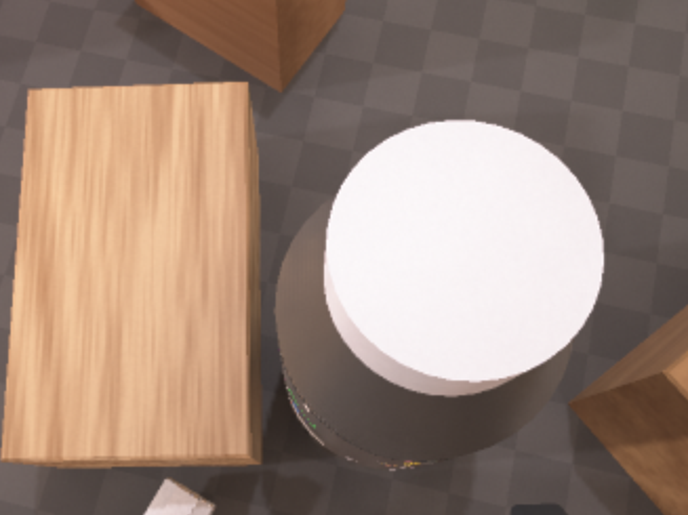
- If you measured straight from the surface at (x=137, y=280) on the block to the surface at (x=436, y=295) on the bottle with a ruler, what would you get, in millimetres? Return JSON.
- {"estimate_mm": 75}
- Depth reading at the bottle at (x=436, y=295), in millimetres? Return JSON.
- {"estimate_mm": 84}
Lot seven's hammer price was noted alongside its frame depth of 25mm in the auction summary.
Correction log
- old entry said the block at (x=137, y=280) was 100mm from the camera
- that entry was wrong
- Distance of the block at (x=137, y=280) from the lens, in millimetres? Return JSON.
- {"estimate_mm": 141}
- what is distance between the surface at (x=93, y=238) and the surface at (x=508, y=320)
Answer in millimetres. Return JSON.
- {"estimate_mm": 89}
